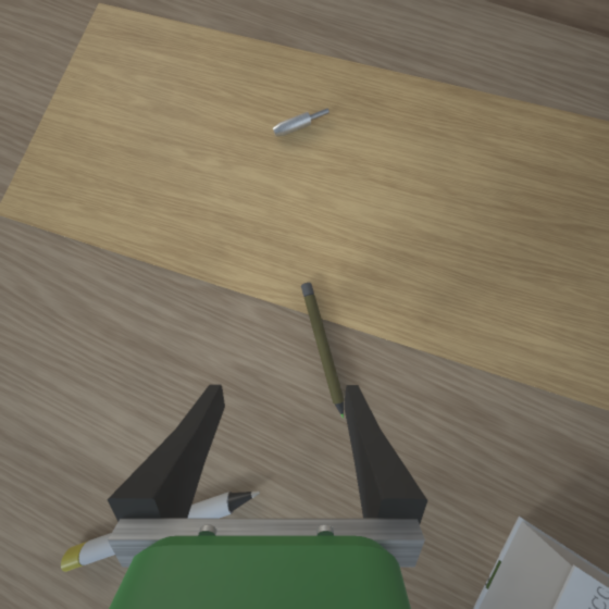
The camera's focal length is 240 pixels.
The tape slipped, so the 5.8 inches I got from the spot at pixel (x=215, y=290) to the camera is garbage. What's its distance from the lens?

7.5 inches

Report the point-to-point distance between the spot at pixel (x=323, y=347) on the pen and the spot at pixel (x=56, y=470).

8.8 inches

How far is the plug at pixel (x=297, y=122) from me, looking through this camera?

7.7 inches

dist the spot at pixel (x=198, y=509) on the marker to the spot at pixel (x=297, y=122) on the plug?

11.8 inches

